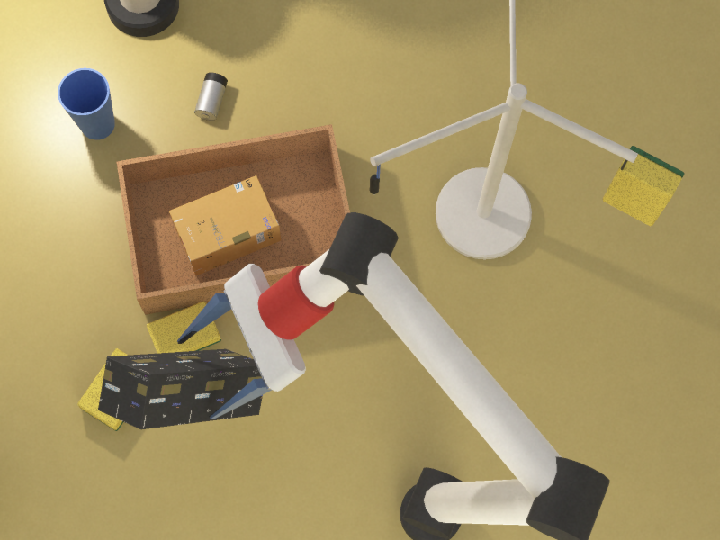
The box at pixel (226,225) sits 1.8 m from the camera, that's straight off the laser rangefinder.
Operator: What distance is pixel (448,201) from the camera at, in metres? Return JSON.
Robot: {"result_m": 1.87}
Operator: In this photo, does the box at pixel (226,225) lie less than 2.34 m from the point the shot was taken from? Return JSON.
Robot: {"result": true}
